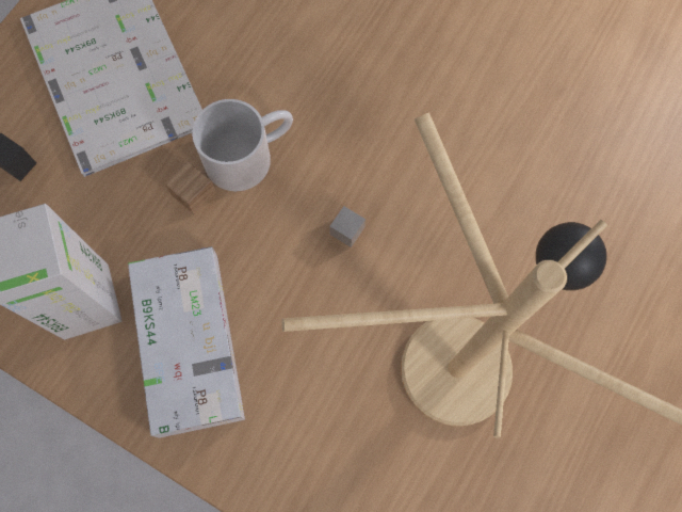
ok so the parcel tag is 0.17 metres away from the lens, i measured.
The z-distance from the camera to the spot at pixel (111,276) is 0.85 metres.
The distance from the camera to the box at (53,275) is 0.65 metres.
